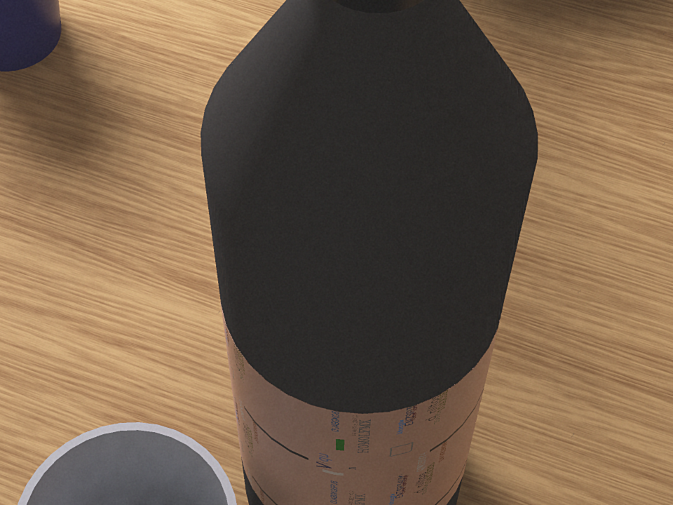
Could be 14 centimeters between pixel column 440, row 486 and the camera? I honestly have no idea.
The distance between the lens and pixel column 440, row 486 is 46.6 centimeters.
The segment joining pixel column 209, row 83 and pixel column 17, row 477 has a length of 21.8 centimeters.
